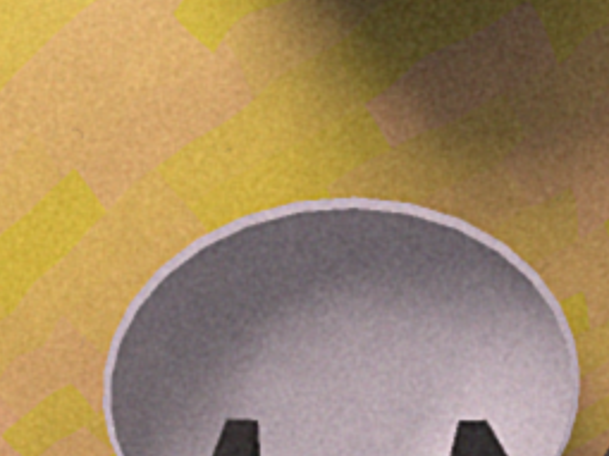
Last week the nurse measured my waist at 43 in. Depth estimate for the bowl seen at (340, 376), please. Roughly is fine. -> About 7 in.
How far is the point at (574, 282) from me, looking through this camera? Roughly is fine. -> 7 in or so.
